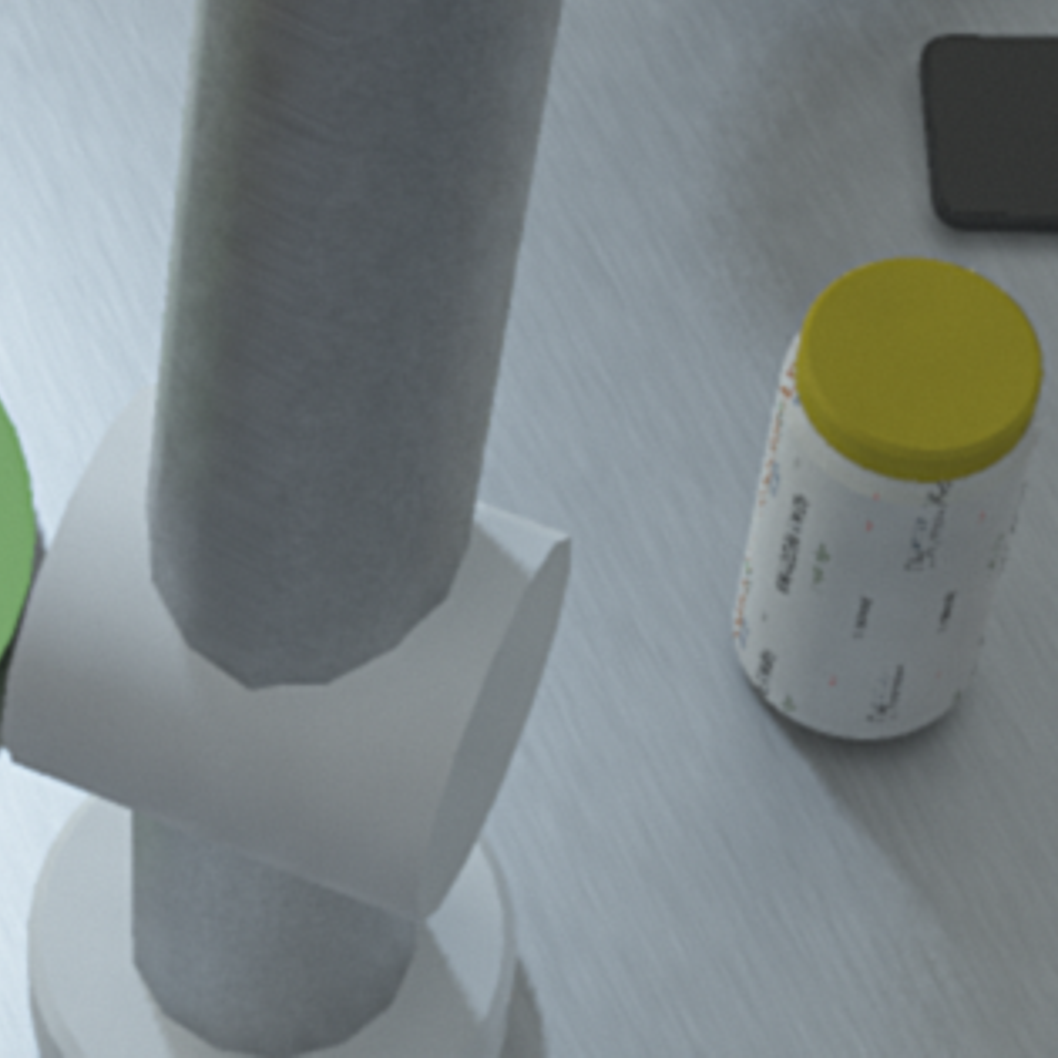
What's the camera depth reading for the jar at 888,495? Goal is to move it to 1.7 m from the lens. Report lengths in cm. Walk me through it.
True span ≈ 6.9 cm
Edges: (765, 467), (1013, 529)
Apparent span = √((1013 − 765)² + (529 − 467)²) = 256 px
Focal length ≈ 5100 px
Distance = focal length × true span ÷ apparent span = 5100 × 6.9 ÷ 256 = 137.5 cm
